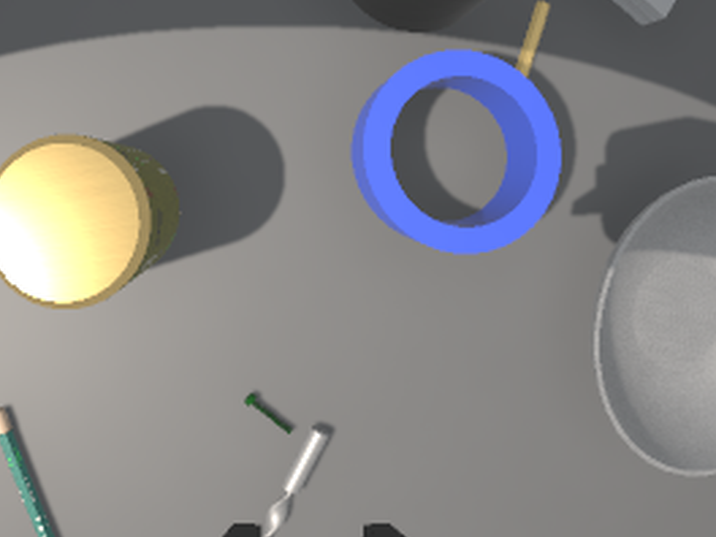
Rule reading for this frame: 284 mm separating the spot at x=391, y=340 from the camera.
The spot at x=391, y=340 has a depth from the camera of 284 mm.
